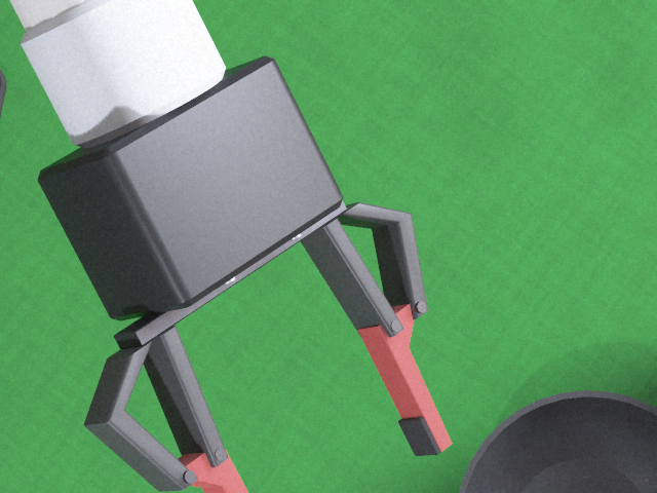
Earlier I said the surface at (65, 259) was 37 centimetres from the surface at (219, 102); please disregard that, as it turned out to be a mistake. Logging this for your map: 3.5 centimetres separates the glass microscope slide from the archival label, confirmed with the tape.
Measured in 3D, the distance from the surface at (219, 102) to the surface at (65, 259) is 29.7 centimetres.
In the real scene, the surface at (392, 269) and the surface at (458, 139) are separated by 23.1 centimetres, point to point.
